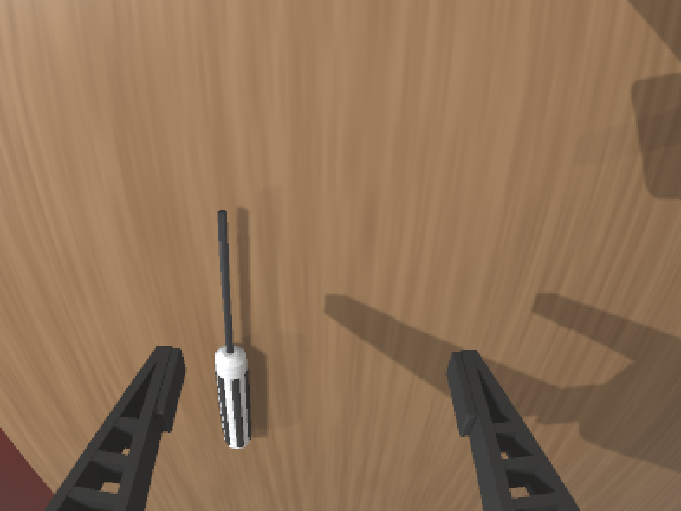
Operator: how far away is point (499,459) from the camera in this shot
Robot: 97 millimetres
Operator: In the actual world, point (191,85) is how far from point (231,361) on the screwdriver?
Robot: 104 millimetres
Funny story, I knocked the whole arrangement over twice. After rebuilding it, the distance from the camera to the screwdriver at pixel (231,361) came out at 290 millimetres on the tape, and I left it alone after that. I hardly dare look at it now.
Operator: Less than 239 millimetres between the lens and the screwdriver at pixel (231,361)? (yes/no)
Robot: no
